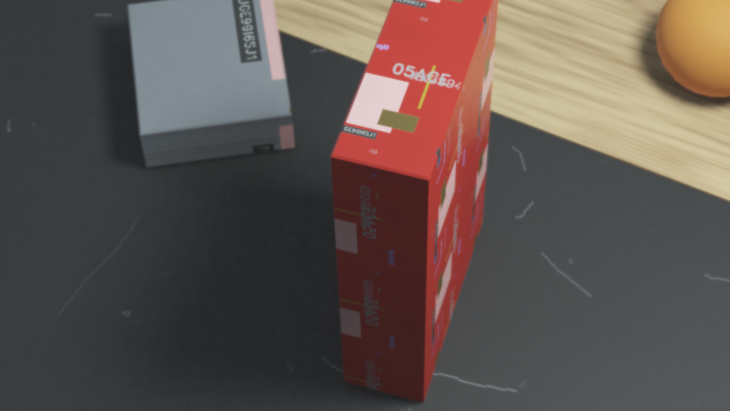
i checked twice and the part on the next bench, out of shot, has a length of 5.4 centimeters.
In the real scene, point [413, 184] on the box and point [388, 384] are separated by 15.4 centimeters, point to point.
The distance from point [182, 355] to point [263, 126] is 11.7 centimeters.
